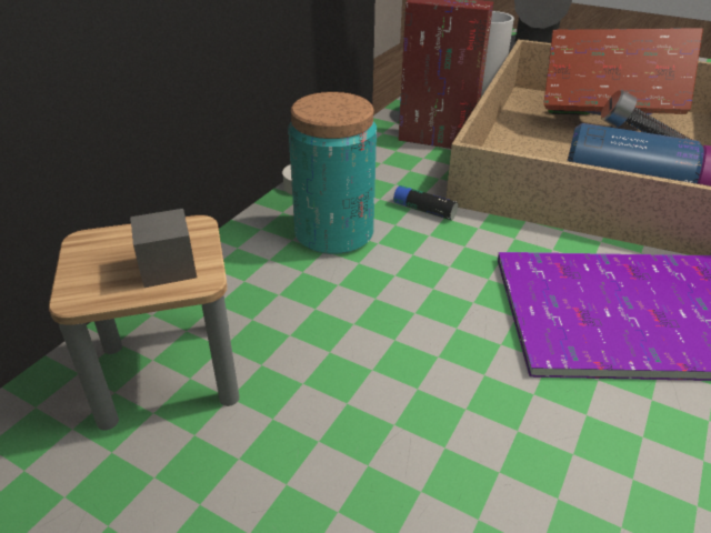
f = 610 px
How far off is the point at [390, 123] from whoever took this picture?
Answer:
87.6 cm
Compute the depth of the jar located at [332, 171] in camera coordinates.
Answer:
55.7 cm
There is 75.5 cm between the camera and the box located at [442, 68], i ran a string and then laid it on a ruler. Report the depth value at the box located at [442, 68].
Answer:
75.5 cm
